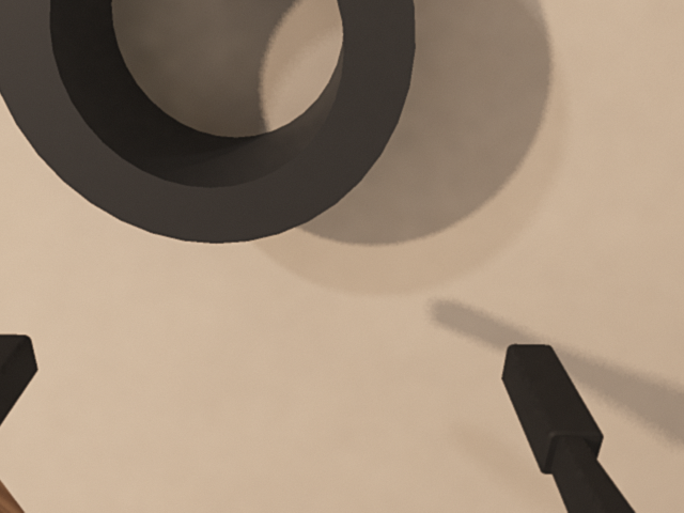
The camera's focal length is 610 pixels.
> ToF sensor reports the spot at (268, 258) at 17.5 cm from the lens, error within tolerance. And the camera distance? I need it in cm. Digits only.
17.5
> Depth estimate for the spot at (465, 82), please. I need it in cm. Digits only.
15.2
